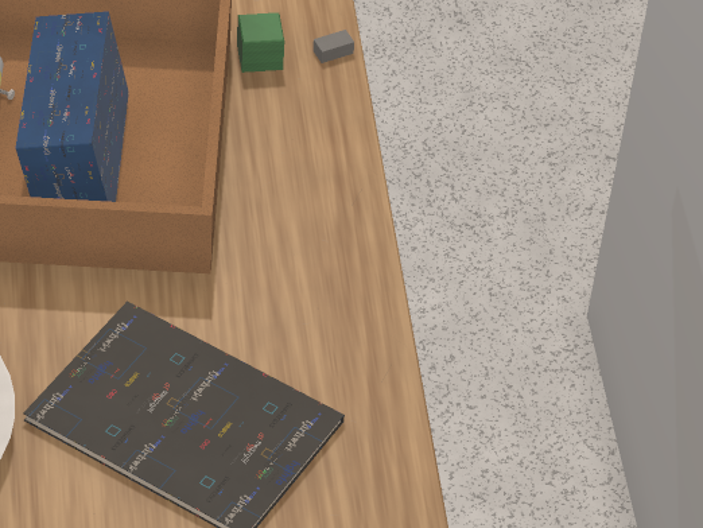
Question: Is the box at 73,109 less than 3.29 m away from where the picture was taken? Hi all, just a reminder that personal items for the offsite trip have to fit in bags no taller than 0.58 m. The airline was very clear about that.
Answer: yep

